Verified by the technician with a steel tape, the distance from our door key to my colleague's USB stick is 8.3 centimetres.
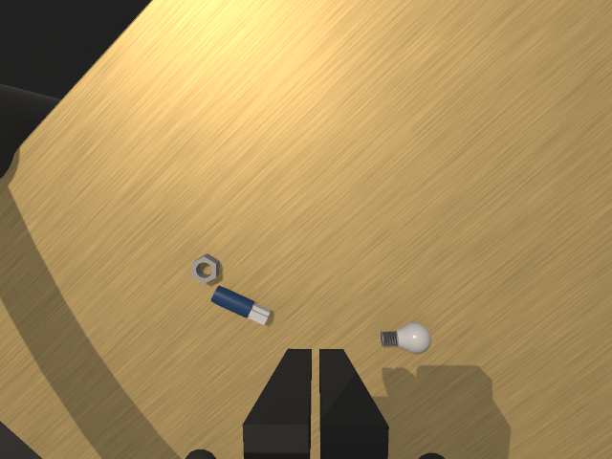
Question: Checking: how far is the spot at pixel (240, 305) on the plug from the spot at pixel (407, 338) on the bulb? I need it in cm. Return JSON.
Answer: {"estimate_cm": 13.2}

